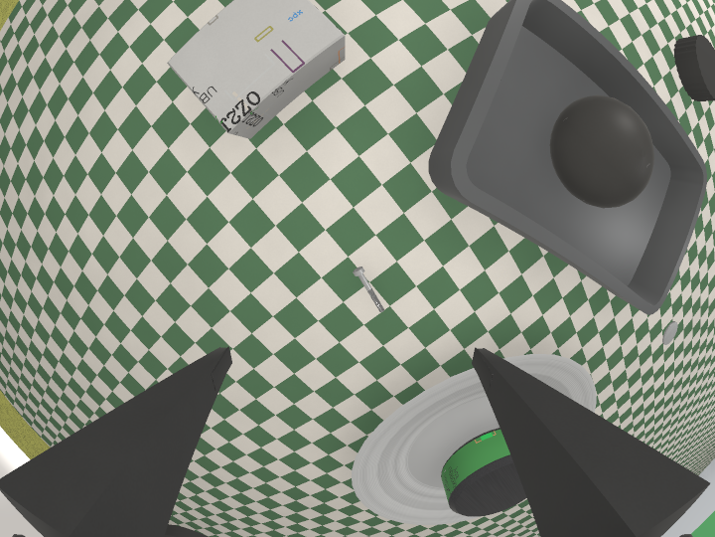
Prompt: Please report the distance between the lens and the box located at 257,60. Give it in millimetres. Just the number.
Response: 103

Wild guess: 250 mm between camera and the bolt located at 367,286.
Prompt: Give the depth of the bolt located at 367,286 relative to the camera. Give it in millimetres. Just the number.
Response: 164

